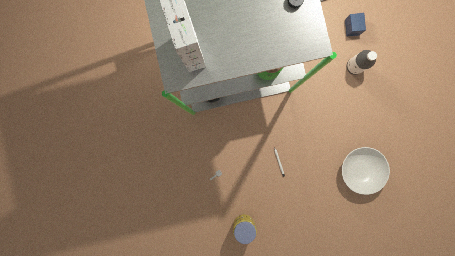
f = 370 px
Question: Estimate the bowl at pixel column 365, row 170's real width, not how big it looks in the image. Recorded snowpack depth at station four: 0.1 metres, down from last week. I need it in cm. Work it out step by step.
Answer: Depth ≈ 140.4 cm
Endpoints: (344, 160), (387, 181)
Span in the image = √((387 − 344)² + (181 − 160)²) = 48 px
Actual span = depth × span in the image / focal length = 140.4 × 48 / 370 = 18.2 cm
